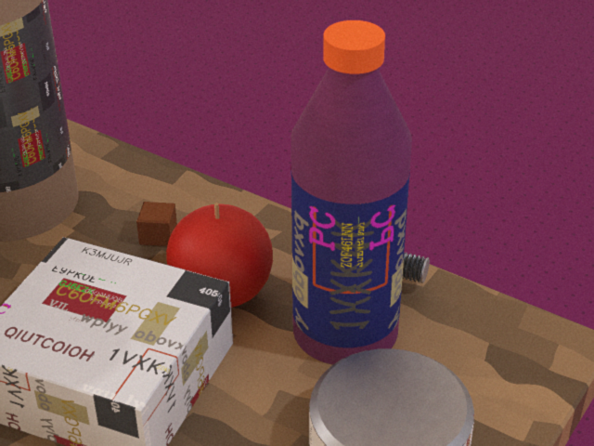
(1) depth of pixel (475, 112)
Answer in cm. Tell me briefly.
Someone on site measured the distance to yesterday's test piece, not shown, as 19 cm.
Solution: About 257.9 cm.
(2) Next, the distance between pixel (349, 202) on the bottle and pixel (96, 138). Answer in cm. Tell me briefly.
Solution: It comes to 31.8 cm.
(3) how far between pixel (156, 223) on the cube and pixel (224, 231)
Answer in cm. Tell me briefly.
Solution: The distance is about 8.3 cm.
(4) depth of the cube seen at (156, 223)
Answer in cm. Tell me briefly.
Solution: Depth: 70.7 cm.
